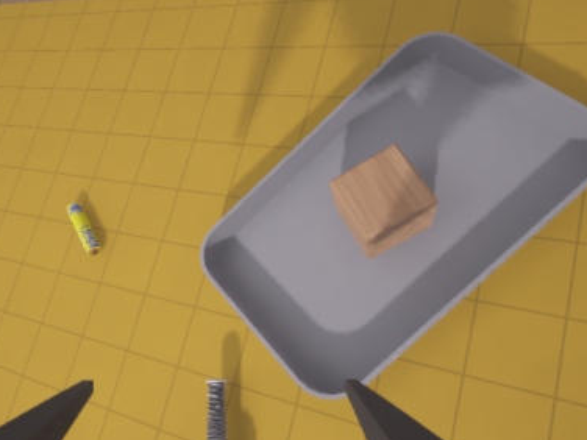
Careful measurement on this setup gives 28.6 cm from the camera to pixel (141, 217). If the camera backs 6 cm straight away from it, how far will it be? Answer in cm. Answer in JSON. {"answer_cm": 34.6}
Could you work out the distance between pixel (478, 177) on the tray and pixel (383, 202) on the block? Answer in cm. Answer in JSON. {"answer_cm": 6.8}
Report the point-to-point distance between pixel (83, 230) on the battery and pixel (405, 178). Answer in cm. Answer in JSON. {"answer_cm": 21.6}
